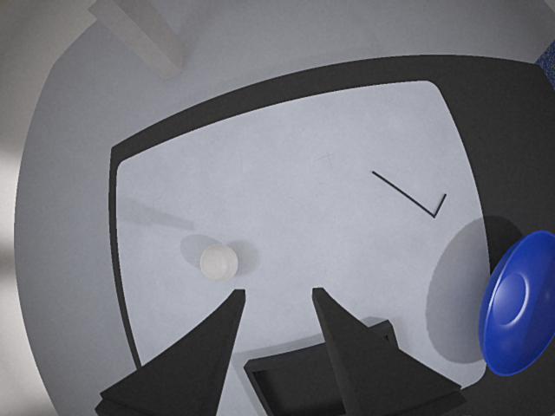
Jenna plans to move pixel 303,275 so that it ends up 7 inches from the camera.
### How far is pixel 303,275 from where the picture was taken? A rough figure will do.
That's 9 inches.

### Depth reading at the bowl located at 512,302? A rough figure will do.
Roughly 6 inches from the viewpoint.

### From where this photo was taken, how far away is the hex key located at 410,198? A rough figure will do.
Its depth is about 8 inches.

